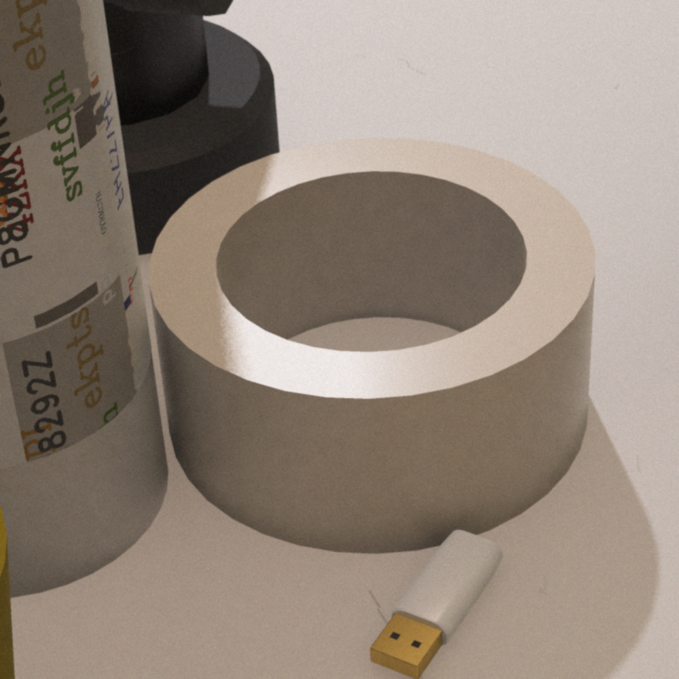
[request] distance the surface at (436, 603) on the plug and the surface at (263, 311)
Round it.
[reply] 11 centimeters
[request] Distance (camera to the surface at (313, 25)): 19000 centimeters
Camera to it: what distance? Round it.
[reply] Roughly 63 centimeters. The 19000 centimeters figure must have the wrong number or unit.
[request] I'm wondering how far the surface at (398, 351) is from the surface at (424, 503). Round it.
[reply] 4 centimeters
